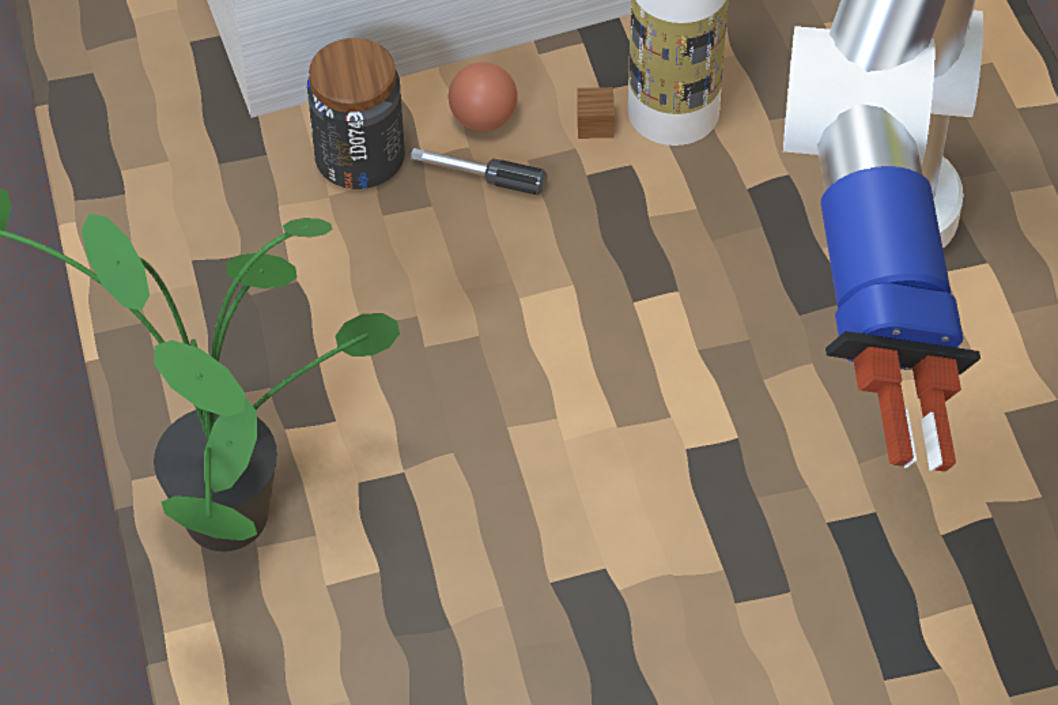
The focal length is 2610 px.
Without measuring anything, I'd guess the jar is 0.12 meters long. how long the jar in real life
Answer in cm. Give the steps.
Distance ≈ 207.8 cm
Edge pixels: (350, 38), (361, 189)
Size in pixels = √((361 - 350)² + (189 - 38)²) = 151 px
True size = distance × size in pixels / focal length = 207.8 × 151 / 2610 = 12.0 cm
